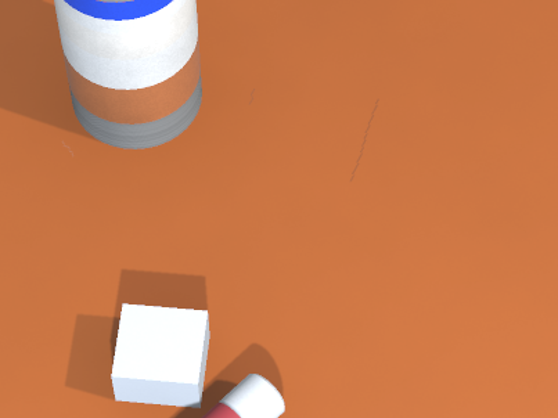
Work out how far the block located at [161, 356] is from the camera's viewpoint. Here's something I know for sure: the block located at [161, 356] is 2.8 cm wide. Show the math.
Real size = 2.8 cm (your figure)
Edges: (115, 351), (206, 359)
Size in pixels = sqrt((206 - 115)**2 + (359 - 351)**2) = 91 px
Focal length ~ 1920 px
Depth = focal length * real size / size in pixels = 1920 * 2.8 / 91 = 59.1 cm
